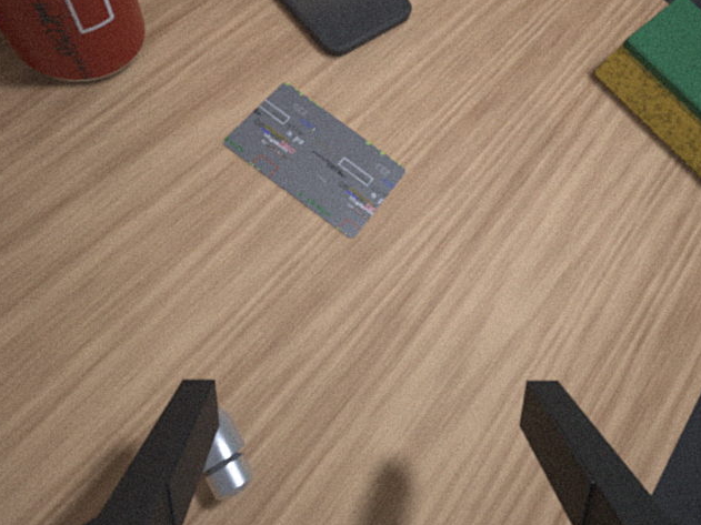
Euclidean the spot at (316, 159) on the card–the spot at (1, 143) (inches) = 6
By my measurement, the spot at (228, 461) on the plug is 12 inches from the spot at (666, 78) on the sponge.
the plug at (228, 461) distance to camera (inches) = 7
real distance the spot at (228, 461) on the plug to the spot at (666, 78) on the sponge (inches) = 12
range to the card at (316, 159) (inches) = 10
